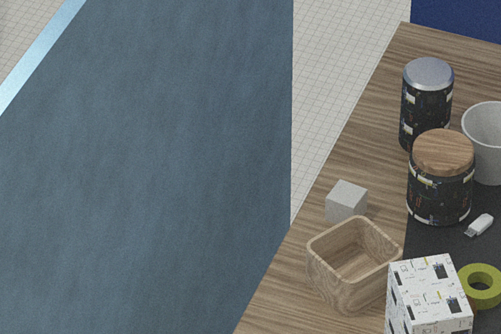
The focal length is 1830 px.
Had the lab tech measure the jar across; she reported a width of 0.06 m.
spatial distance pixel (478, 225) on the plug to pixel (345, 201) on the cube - 0.13 m
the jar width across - 0.06 m
